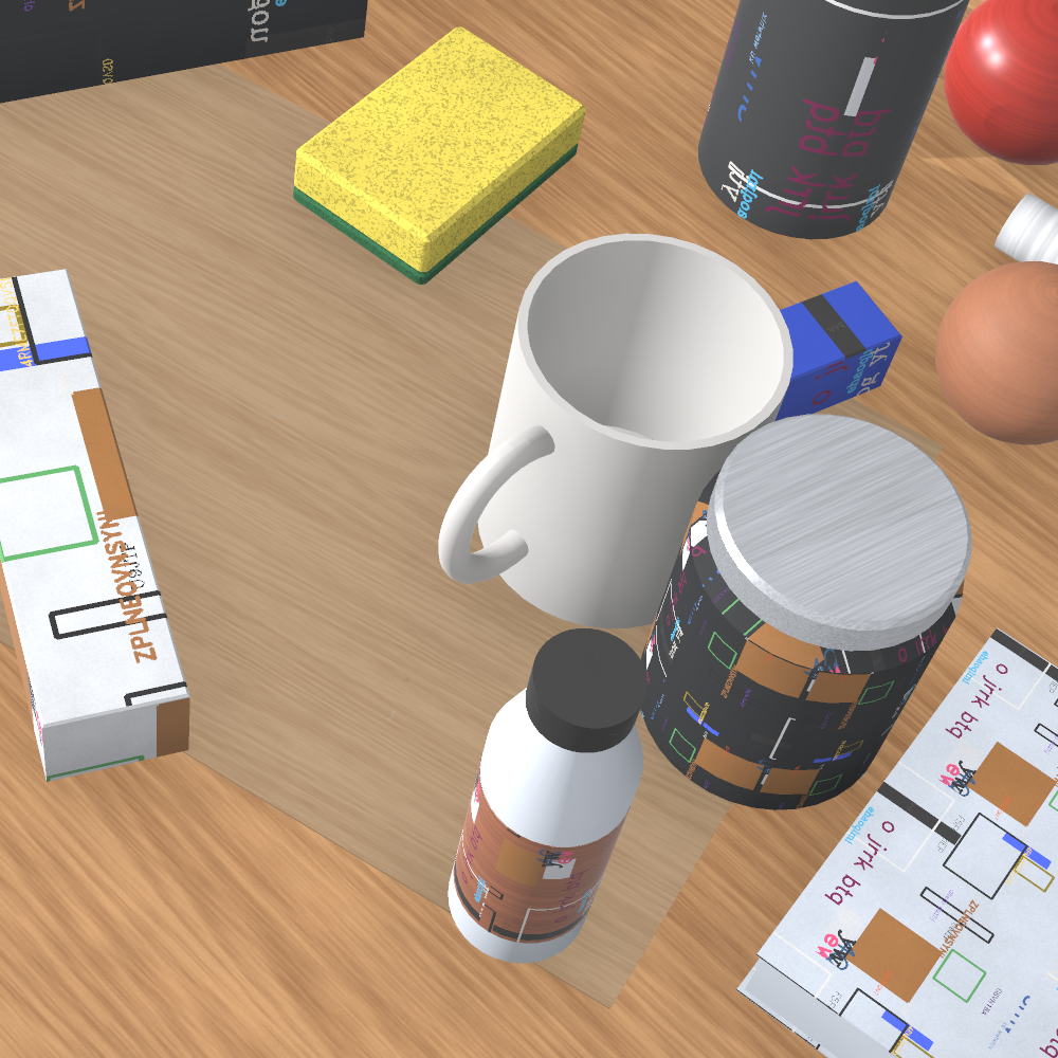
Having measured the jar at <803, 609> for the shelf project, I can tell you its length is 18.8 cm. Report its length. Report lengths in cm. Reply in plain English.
It's 18.8 cm long.
